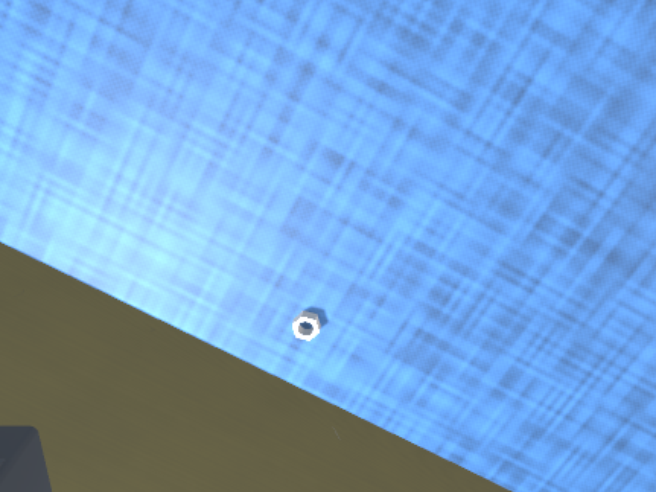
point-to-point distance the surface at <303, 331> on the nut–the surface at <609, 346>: 12 cm.
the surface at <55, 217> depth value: 27.1 cm.
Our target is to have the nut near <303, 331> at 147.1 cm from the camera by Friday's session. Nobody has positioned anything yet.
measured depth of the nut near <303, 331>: 27.8 cm.
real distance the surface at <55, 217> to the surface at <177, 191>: 4.9 cm.
